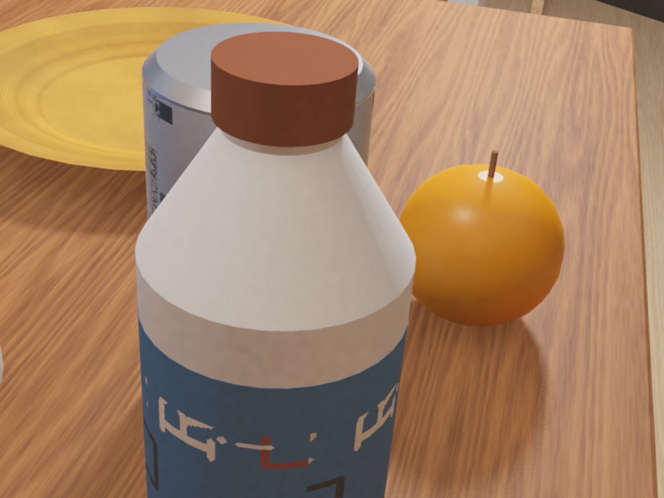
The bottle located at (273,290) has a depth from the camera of 19 cm.
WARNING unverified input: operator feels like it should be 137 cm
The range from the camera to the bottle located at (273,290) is 19 cm.
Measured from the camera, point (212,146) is 20 cm away.
